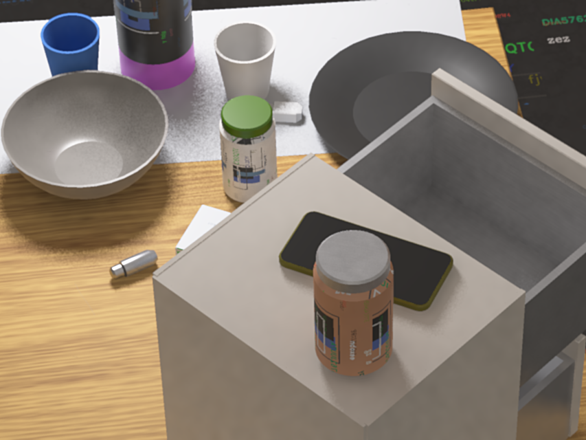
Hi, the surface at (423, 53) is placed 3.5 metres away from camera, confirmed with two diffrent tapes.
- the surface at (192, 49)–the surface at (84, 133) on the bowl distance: 0.2 metres.
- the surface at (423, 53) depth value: 3.5 metres.
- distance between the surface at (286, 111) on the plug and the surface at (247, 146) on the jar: 0.19 metres.
